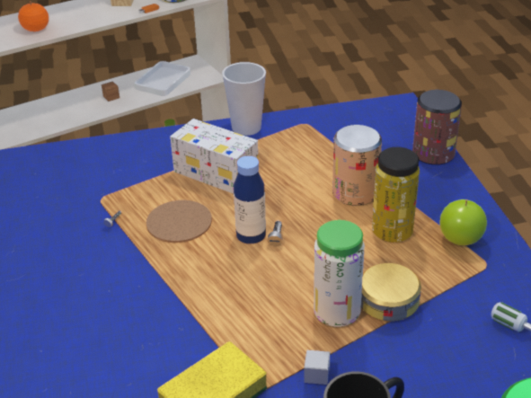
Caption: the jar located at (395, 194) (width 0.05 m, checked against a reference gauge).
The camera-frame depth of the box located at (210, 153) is 1.07 m.
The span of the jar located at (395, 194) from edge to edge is 0.05 m.
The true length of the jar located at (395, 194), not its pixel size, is 0.12 m.
